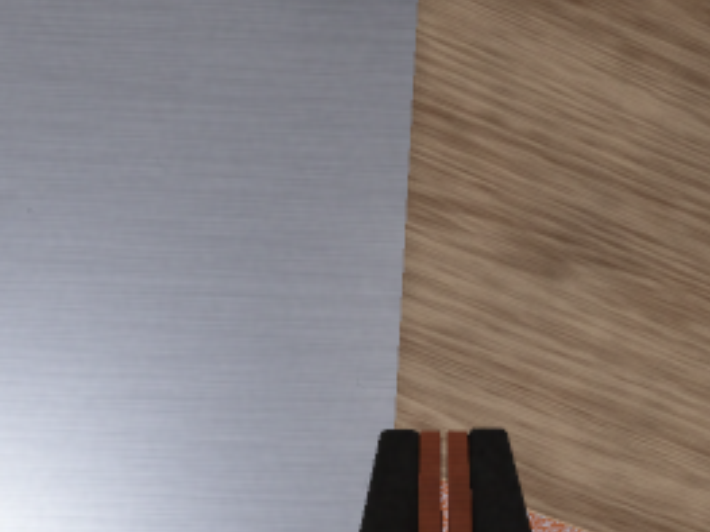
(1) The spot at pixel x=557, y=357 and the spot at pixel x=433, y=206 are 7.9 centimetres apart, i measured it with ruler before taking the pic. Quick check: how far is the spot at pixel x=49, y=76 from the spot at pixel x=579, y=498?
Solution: 26.2 centimetres
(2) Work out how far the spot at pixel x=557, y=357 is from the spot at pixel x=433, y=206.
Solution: 7.9 centimetres
